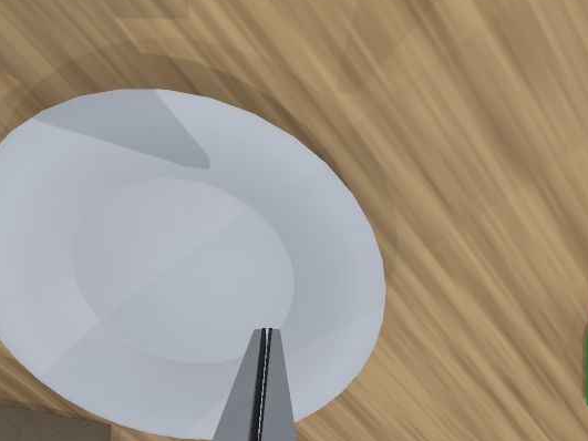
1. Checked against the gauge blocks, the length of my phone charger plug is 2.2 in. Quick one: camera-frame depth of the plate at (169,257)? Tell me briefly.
The plate at (169,257) is at a depth of 7.7 in.
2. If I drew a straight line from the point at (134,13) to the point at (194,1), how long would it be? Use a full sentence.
From the point at (134,13) to the point at (194,1) it is 0.8 in.
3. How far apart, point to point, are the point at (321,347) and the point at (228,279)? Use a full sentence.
Between the point at (321,347) and the point at (228,279), the distance is 1.8 in.
